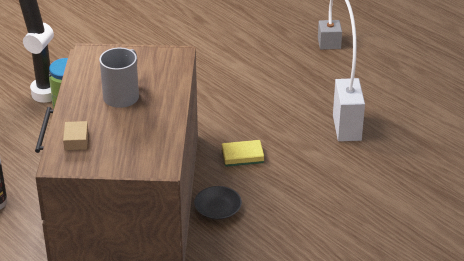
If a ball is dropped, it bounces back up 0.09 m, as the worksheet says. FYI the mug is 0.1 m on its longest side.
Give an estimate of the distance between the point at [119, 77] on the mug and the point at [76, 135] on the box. 0.13 m
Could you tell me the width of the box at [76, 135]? 0.04 m
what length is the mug 0.1 m
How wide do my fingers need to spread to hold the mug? 0.06 m
